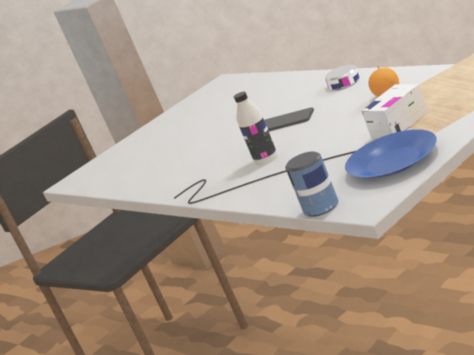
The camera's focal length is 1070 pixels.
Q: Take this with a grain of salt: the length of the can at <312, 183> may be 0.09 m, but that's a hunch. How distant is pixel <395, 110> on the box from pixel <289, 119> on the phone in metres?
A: 0.4 m
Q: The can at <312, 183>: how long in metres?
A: 0.13 m
